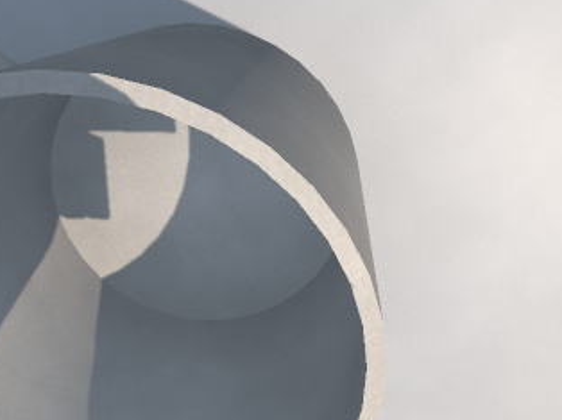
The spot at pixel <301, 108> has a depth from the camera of 12.2 cm.
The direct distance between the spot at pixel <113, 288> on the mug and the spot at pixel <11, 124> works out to 6.6 cm.
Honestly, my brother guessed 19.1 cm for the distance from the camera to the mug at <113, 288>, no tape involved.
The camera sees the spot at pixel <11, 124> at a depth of 14.2 cm.
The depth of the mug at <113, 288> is 19.3 cm.
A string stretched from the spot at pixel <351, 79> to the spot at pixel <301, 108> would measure 5.4 cm.
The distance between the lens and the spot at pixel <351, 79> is 17.1 cm.
